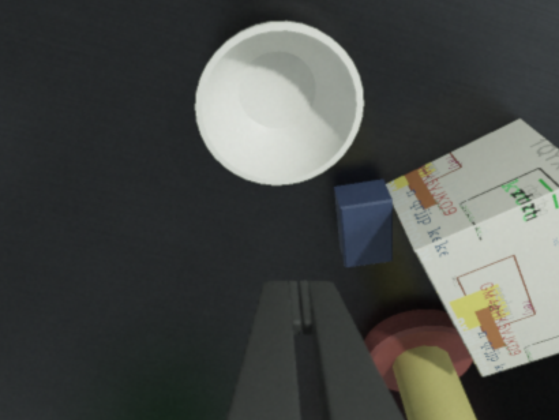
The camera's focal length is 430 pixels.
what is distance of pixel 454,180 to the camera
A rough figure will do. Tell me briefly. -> It's roughly 25 centimeters from the lens.
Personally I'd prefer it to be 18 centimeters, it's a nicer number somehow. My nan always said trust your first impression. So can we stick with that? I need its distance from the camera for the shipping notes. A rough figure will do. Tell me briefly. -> It's about 25 centimeters away.
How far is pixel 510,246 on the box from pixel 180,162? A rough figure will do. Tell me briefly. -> approx 19 centimeters
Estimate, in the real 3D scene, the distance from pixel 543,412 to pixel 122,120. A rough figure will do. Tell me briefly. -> 49 centimeters
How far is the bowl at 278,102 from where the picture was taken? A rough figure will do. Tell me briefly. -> That's 24 centimeters.
